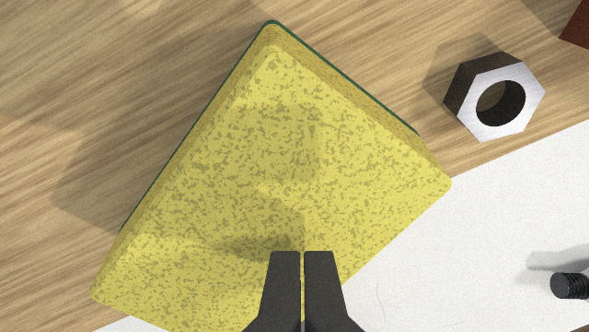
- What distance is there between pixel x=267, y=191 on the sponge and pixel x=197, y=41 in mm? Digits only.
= 57
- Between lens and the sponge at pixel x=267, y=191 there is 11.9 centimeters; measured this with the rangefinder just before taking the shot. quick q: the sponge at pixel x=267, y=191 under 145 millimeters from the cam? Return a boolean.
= true
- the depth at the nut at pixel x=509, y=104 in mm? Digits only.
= 142
